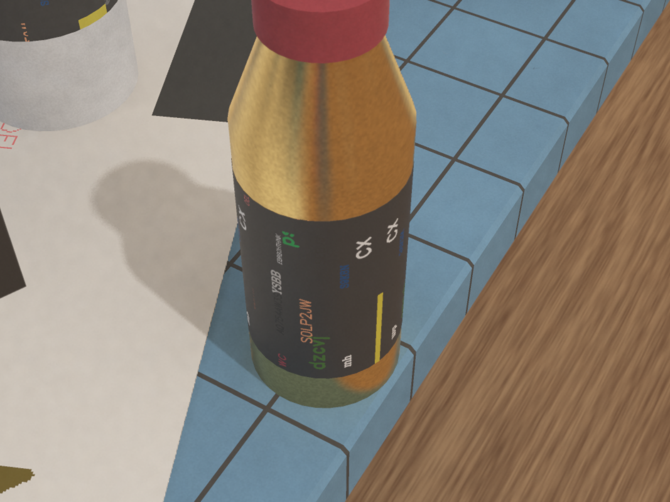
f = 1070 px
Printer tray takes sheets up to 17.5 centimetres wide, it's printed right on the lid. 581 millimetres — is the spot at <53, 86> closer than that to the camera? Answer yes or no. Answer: Yes
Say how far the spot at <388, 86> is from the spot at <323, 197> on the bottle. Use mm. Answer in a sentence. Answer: Going straight from the spot at <323, 197> on the bottle to the spot at <388, 86> covers 29 millimetres.
